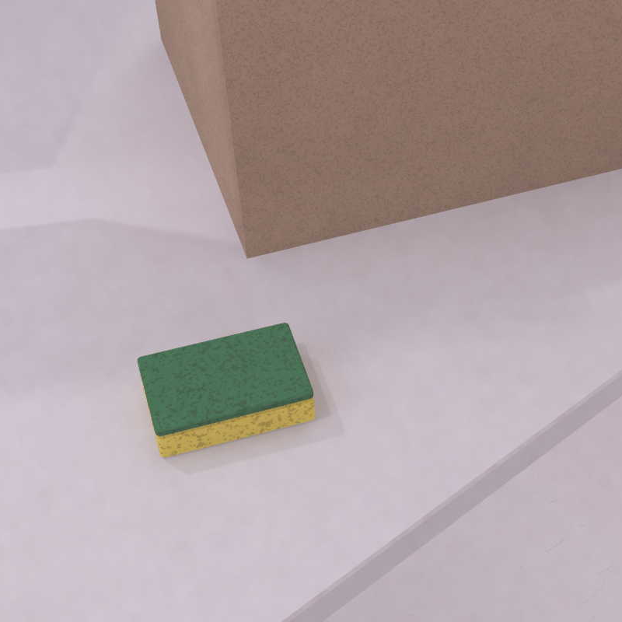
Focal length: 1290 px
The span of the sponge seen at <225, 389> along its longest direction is 4 inches.
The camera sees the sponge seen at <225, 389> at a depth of 33 inches.
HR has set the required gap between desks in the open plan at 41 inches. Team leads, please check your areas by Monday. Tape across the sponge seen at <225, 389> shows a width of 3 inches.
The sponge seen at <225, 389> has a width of 3 inches.
